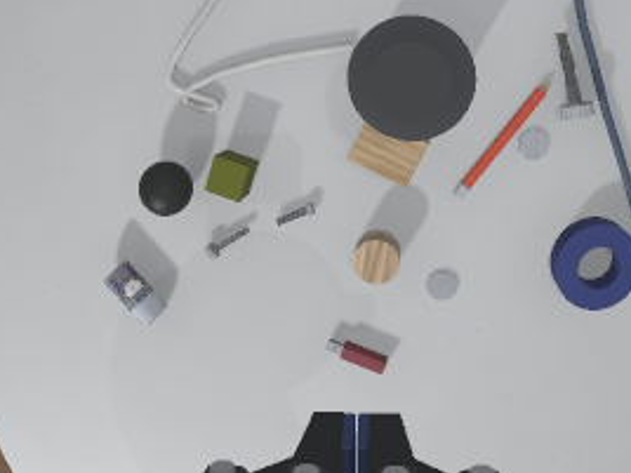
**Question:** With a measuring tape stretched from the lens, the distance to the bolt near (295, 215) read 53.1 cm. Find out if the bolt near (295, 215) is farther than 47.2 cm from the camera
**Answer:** yes

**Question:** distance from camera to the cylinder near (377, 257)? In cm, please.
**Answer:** Depth: 50.7 cm.

